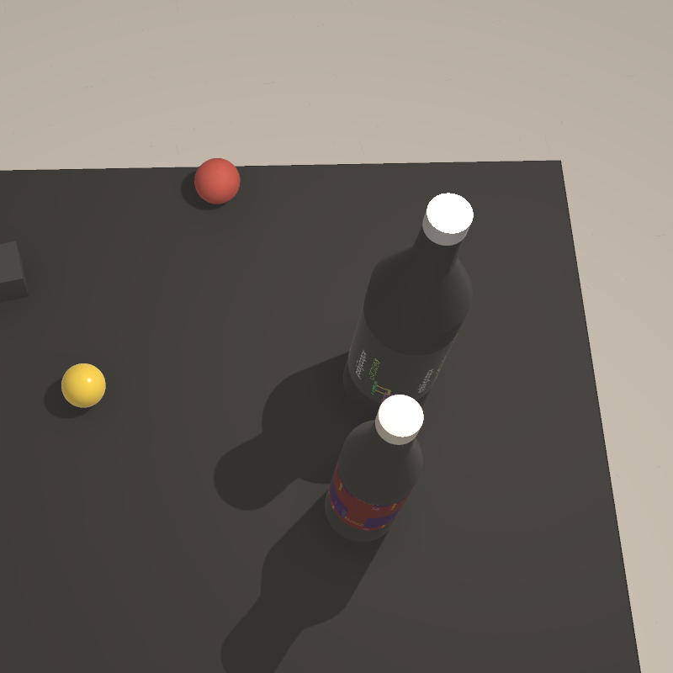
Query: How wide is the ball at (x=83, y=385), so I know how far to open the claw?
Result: About 3.8 cm.
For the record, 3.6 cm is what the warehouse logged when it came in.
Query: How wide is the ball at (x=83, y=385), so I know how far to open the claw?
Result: 3.6 cm.
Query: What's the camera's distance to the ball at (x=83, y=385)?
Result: About 97.5 cm.
